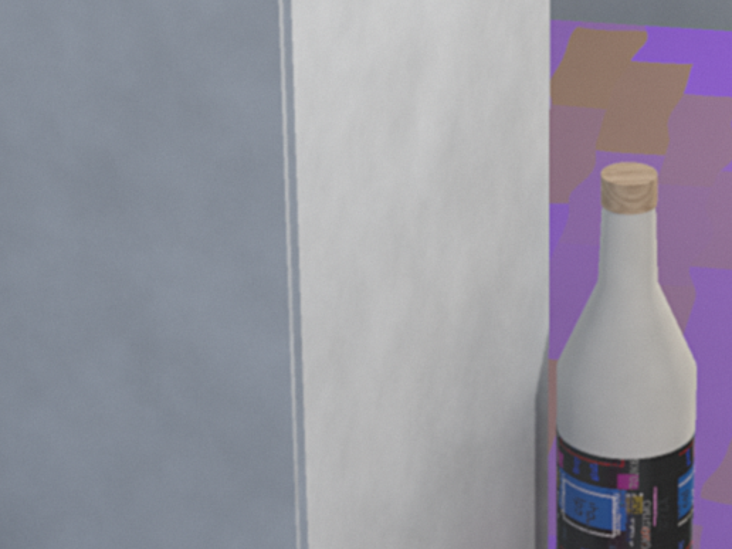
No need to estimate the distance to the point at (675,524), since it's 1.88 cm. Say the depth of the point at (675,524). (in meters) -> I think there's been a mix-up: it looks like 1.88 m, not 1.88 cm.
